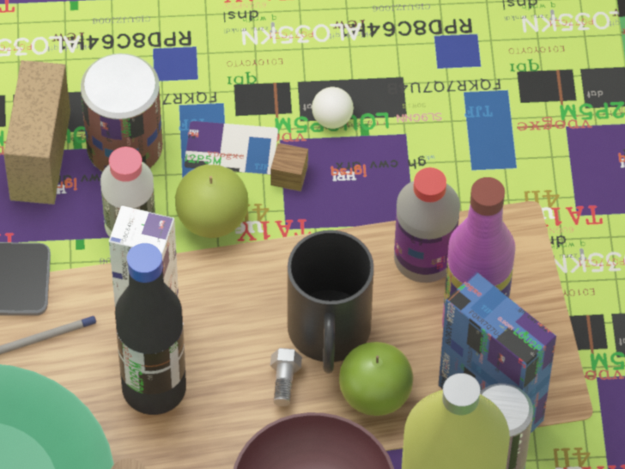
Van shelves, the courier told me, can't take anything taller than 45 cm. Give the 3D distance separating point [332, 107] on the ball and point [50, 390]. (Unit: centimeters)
That's roughly 40 cm.
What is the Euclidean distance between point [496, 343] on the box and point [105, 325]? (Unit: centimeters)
Around 40 cm.
